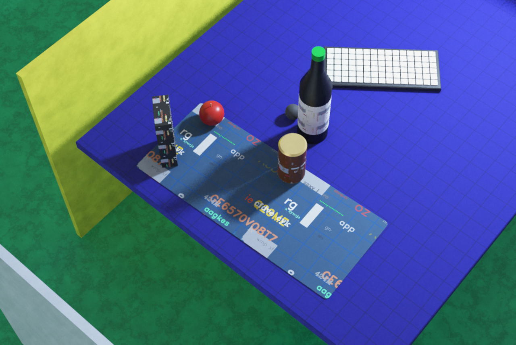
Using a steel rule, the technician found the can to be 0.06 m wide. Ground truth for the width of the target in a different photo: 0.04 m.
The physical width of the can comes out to 0.06 m.
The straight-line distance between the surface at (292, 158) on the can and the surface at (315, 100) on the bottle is 0.13 m.
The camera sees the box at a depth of 1.84 m.
